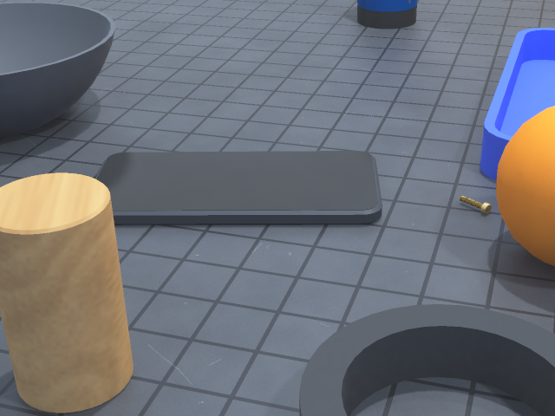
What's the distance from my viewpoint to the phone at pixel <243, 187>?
0.451 meters

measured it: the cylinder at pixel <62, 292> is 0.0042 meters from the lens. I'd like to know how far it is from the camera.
That 0.0042 meters doesn't fit this picture. I'd estimate 0.287 meters.

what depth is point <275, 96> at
0.591 meters

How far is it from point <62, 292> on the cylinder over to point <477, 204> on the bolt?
0.233 meters

